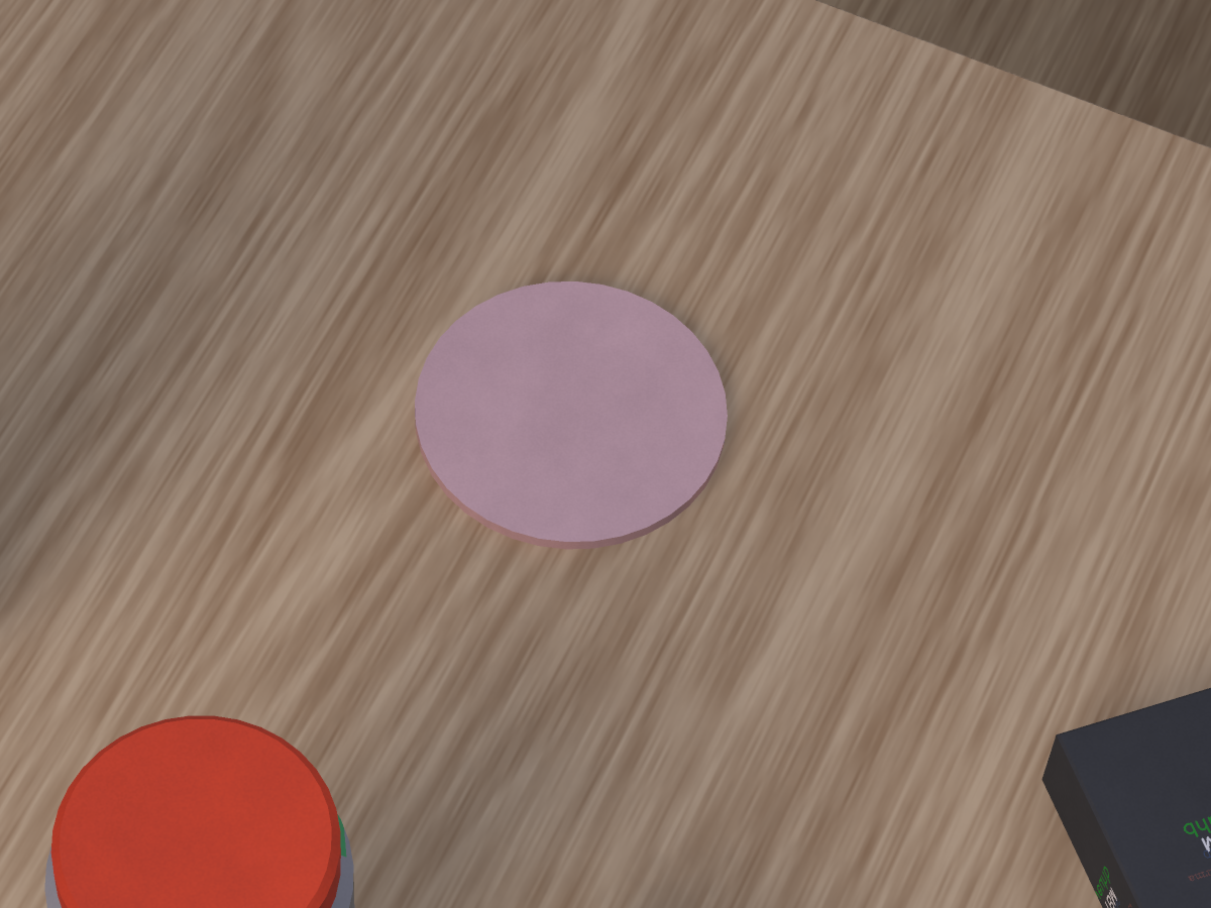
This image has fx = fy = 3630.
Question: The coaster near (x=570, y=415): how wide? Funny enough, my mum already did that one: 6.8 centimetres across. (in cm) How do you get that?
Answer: Real size = 6.8 cm (from the question)
Answer: 6.8 cm
